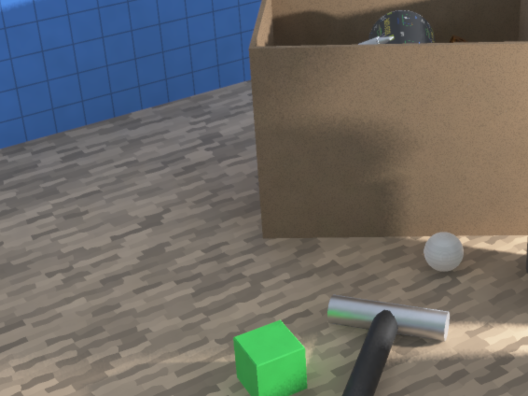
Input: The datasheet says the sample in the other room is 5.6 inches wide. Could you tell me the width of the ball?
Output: Roughly 1.5 inches.
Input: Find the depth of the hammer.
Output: I'd estimate 33.2 inches.
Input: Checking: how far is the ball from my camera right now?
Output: It's 38.2 inches away.
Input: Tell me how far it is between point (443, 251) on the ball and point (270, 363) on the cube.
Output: My estimate is 9.4 inches.
